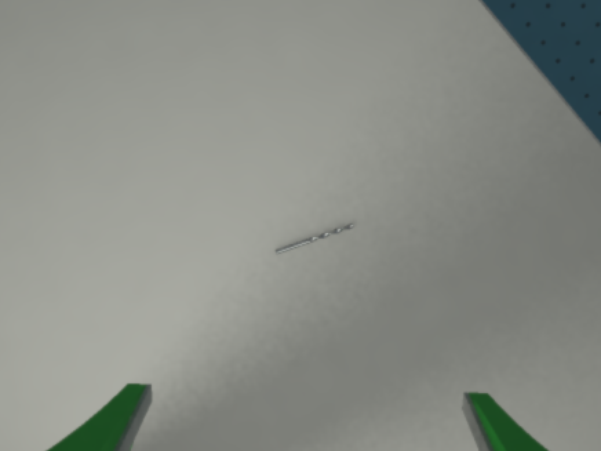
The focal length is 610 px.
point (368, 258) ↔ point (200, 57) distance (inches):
6.8
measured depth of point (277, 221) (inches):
16.3
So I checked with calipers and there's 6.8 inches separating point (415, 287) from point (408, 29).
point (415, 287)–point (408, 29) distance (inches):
6.8
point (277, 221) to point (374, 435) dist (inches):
7.4
